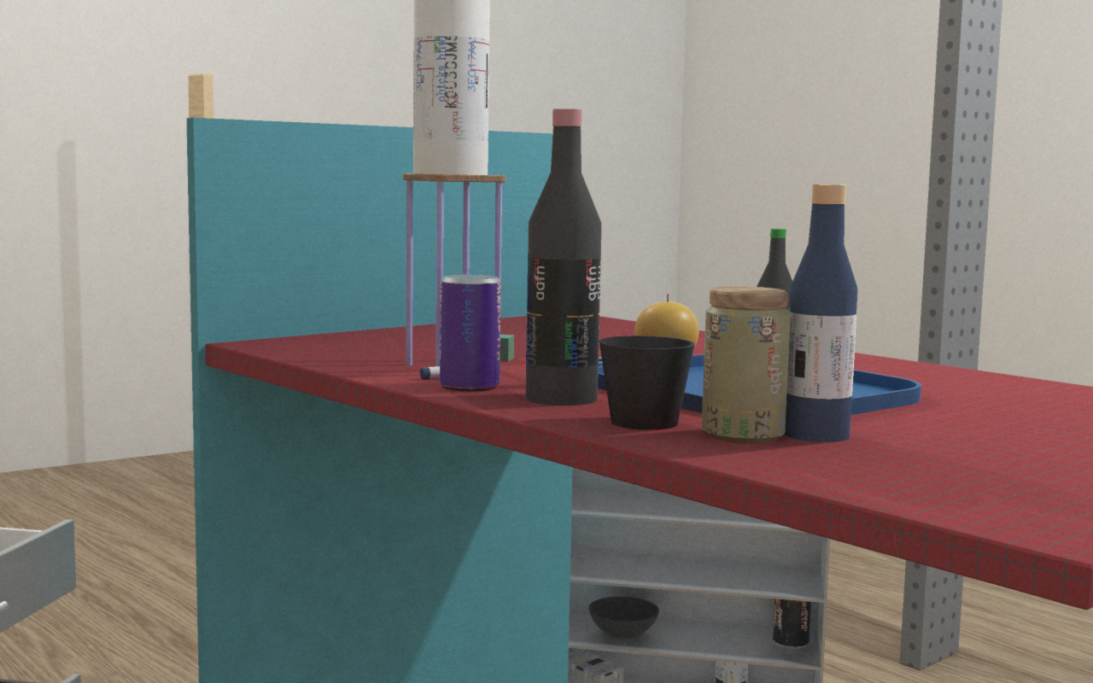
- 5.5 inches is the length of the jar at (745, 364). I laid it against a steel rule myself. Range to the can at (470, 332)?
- Approx. 52.4 inches.
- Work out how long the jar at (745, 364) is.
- 5.5 inches.
